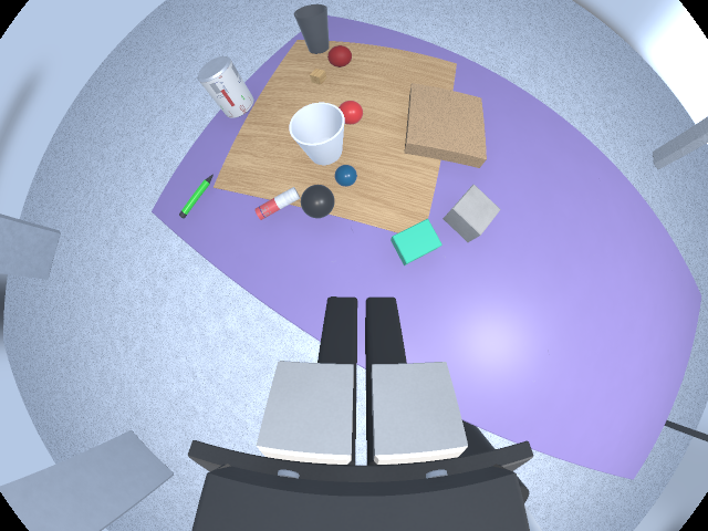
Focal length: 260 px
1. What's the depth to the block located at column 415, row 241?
13.6 inches.
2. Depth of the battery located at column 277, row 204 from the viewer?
14.7 inches.
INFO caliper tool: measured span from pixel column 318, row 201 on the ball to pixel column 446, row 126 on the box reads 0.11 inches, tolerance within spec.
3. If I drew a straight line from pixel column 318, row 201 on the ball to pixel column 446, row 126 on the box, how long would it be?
About 9.4 inches, going by the photo. Is 0.11 inches a typo?
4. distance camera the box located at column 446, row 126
14.1 inches.
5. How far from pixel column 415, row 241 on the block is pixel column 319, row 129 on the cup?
9.2 inches.
